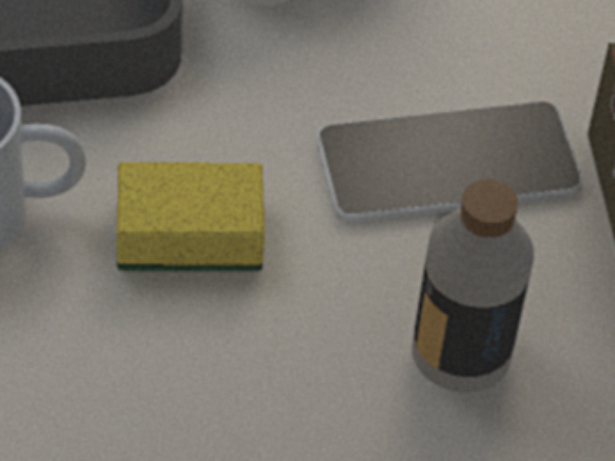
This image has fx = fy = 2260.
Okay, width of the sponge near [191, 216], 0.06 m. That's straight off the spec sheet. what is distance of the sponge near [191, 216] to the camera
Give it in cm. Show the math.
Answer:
Physical size ≈ 6.0 cm, as given
Endpoints: (118, 217), (263, 217)
Size in pixels = 263 − 118 = 145 px
Depth = focal length × physical size ÷ size in pixels = 2260 × 6.0 ÷ 145 = 93.5 cm
